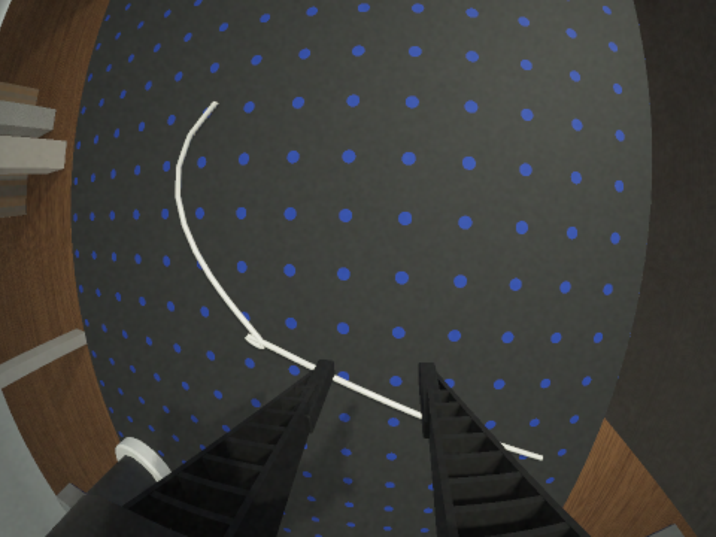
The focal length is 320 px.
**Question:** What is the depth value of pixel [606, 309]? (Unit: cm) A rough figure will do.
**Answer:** 18

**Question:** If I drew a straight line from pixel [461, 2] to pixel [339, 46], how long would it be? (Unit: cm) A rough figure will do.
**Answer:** 9

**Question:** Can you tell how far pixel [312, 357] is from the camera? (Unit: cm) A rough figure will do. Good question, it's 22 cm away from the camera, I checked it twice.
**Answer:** 22

